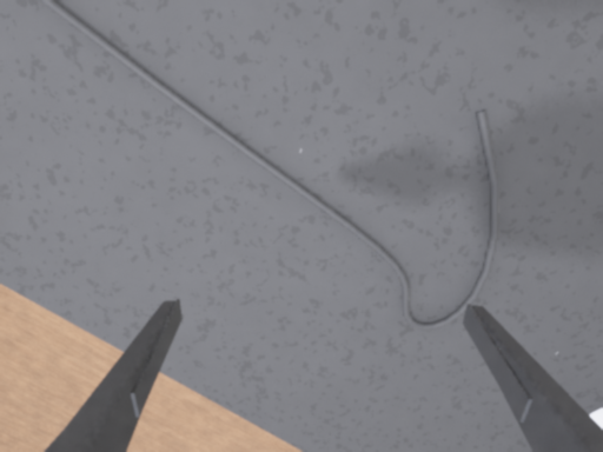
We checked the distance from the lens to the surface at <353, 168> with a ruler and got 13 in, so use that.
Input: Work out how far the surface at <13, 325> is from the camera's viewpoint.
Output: 66.3 in
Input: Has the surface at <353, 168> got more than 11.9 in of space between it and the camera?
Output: yes
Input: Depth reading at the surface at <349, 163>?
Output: 12.9 in
